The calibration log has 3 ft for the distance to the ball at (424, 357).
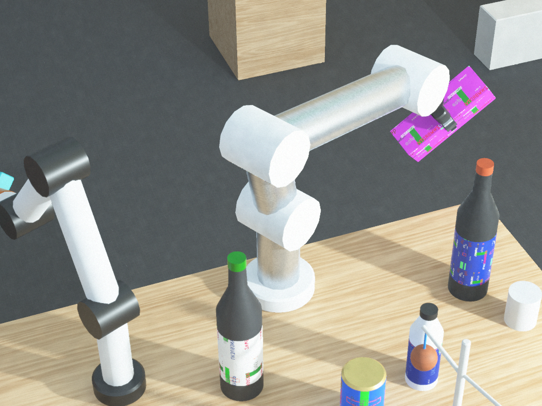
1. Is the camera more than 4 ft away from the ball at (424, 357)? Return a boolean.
false
